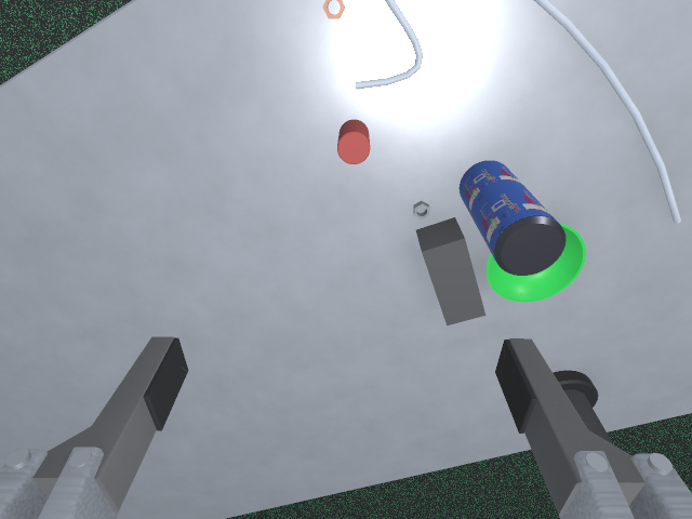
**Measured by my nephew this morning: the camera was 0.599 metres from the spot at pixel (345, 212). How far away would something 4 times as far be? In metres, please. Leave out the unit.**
2.396

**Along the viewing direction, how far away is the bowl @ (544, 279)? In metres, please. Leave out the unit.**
0.639

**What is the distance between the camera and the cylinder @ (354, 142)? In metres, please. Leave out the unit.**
0.479

